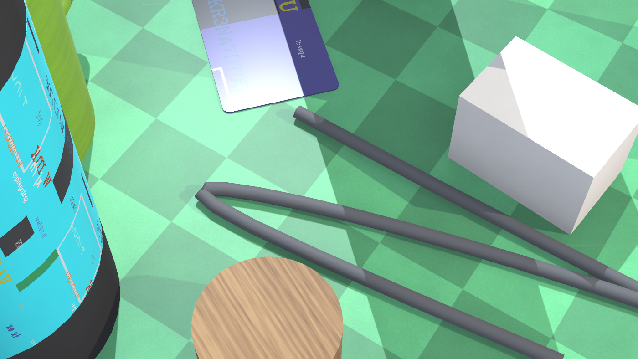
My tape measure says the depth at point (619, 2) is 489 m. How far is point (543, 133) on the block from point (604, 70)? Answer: I'd say 91 mm.
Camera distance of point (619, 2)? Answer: I think there's been a mix-up: it looks like 489 mm, not 489 m.
